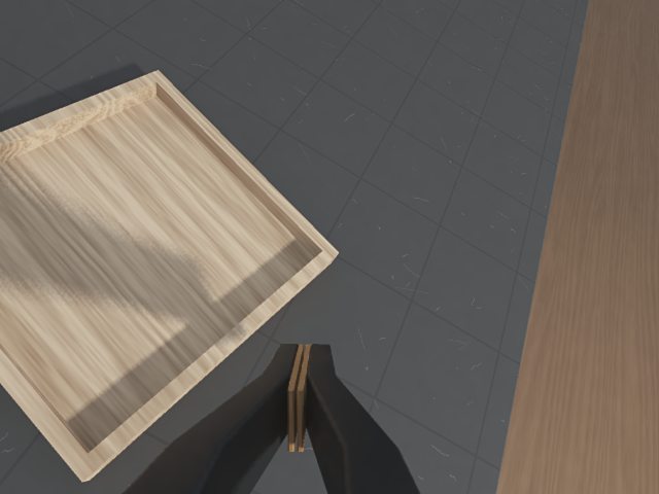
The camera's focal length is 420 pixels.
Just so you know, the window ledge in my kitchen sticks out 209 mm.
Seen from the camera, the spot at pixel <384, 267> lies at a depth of 233 mm.
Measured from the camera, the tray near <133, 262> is 188 mm away.
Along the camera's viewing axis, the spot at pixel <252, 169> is 217 mm out.
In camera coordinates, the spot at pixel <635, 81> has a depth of 1948 mm.
